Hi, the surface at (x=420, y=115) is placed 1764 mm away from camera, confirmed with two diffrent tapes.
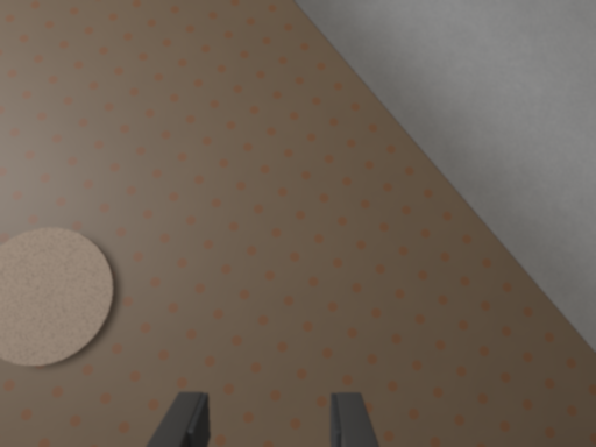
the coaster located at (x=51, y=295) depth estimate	373 mm.
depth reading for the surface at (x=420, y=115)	1764 mm.
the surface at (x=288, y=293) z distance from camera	390 mm.
